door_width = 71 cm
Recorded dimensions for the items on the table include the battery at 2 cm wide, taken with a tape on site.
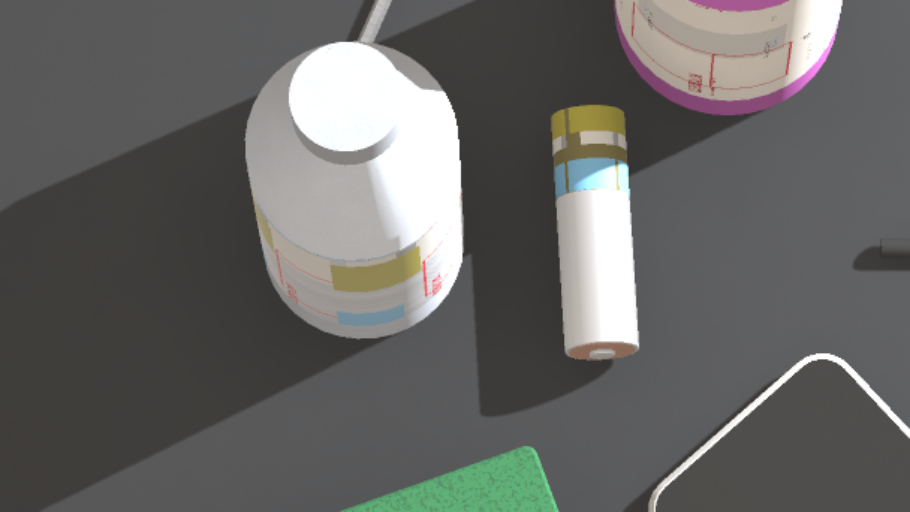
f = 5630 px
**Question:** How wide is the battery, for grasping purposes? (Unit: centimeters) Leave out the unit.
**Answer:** 2

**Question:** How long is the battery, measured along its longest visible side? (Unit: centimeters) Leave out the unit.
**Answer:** 7

